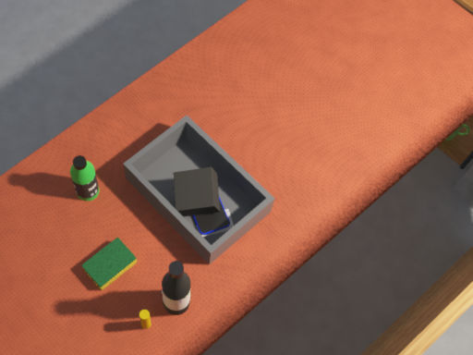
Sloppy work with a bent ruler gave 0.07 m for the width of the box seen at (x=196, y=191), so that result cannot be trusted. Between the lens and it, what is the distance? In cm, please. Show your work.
Real size ≈ 9.8 cm
Endpoints: (175, 194), (217, 189)
Apparent size = √((217 - 175)² + (194 - 189)²) = 42 px
Focal length ≈ 660 px
Depth = focal length · real size / apparent size = 660 · 9.8 / 42 = 154.0 cm
